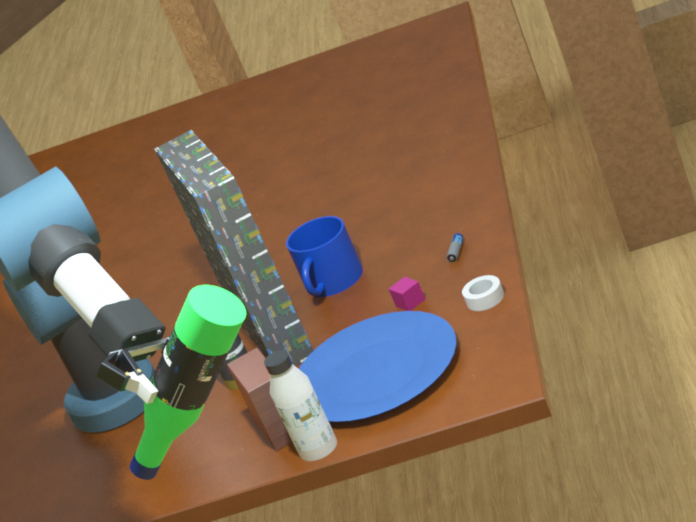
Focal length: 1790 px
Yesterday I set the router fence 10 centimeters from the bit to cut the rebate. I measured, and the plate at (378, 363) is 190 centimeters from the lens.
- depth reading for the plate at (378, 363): 190 centimeters
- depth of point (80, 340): 195 centimeters
